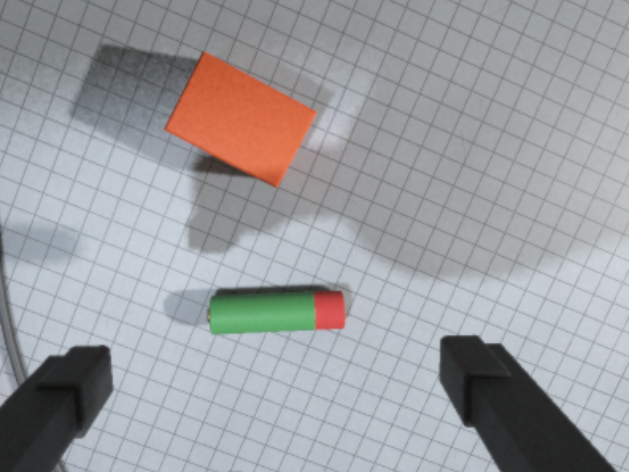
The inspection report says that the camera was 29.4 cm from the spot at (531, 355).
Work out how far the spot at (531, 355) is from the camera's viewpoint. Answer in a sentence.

The distance between the lens and the spot at (531, 355) is 29.4 cm.

